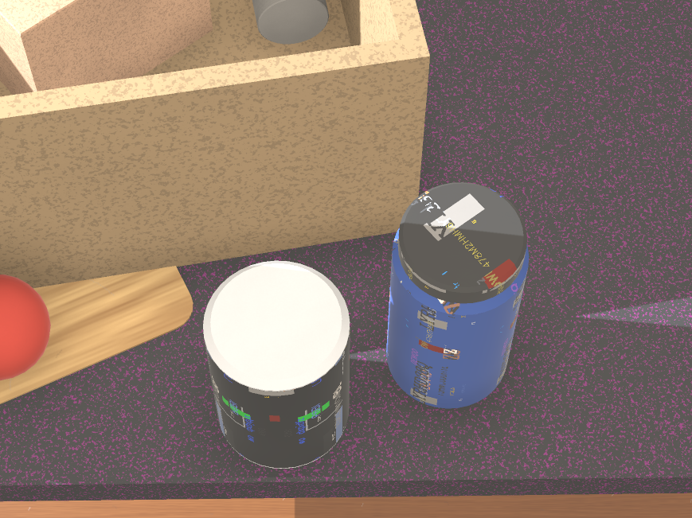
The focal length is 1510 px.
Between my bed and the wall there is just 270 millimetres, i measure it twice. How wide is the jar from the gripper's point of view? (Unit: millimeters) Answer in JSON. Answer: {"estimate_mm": 68}
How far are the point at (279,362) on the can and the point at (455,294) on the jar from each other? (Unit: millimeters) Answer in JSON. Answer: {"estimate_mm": 93}
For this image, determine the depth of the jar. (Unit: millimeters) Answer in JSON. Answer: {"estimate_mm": 742}
